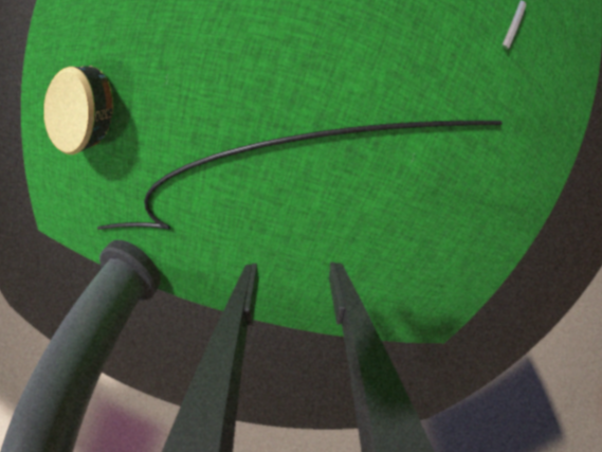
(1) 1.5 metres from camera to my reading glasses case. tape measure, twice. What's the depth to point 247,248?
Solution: Somewhere near 0.241 metres.
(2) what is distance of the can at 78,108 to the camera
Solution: The camera is 0.125 metres from the can at 78,108.
